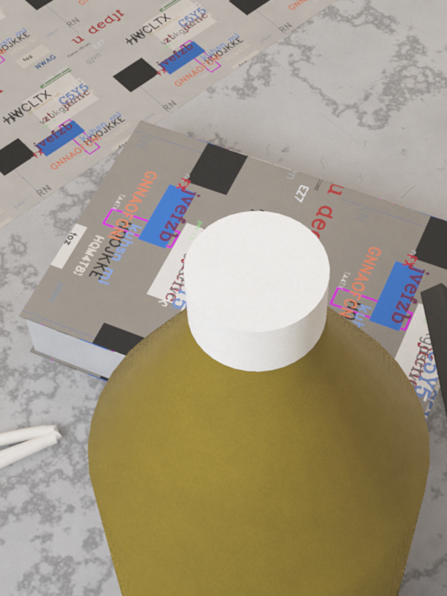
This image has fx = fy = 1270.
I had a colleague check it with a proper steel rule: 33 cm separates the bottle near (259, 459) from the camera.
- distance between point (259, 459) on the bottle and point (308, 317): 5 cm
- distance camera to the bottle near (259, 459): 33 cm
